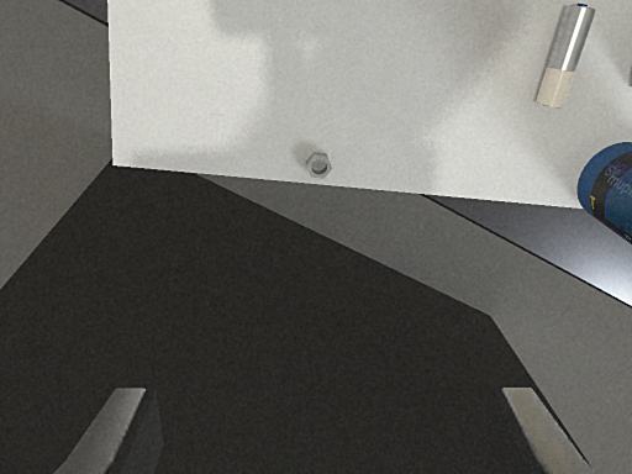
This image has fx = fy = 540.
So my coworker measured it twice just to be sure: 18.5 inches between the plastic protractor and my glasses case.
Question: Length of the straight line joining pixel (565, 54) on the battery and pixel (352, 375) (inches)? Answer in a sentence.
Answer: Pixel (565, 54) on the battery and pixel (352, 375) are 21 inches apart.

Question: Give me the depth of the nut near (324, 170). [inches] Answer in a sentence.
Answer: Relative to the camera, the nut near (324, 170) sits at a depth of 12 inches.

